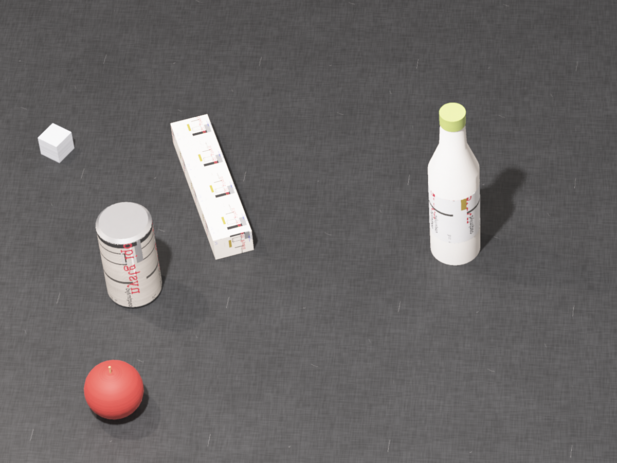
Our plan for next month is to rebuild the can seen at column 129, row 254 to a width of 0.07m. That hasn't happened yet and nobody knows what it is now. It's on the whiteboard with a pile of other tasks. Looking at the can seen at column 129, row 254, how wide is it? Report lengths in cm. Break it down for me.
Distance ≈ 288.7 cm
Opposite edges: (101, 259), (156, 250)
Apparent span = √((156 - 101)² + (259 - 250)²) = 56 px
Focal length ≈ 2460 px
Physical span = distance · apparent span / focal length = 288.7 · 56 / 2460 = 6.6 cm
